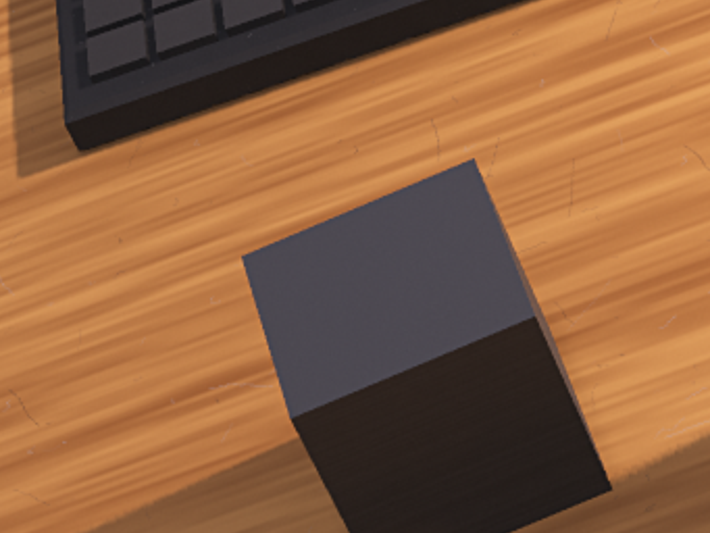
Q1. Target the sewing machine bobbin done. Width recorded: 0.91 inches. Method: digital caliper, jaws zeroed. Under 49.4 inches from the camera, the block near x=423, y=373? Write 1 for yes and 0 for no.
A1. 1

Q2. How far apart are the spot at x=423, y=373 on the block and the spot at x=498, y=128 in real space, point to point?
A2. 5.8 inches

